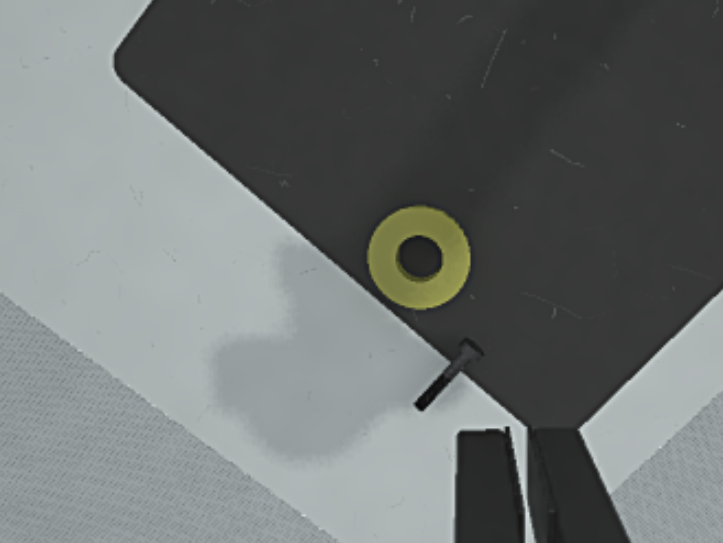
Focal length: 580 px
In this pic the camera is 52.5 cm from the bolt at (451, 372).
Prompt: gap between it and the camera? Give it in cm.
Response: That's 52.5cm.

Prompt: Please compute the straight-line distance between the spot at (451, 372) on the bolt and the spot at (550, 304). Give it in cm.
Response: 11.2cm

